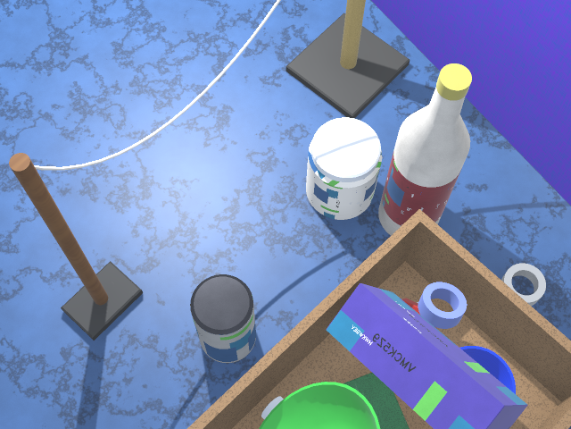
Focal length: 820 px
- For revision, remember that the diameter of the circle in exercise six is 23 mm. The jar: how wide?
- approx. 82 mm
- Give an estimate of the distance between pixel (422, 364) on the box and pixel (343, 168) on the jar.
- approx. 254 mm
